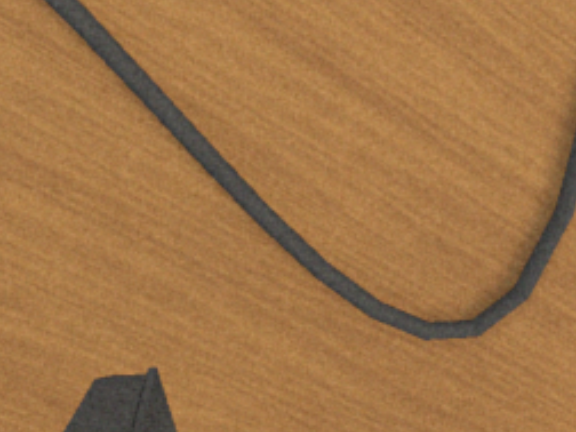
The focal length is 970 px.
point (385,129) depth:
10 inches
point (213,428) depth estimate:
11 inches
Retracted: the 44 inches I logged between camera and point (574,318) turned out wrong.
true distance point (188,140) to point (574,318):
5 inches
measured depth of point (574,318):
12 inches
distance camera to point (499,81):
10 inches
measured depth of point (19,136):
10 inches
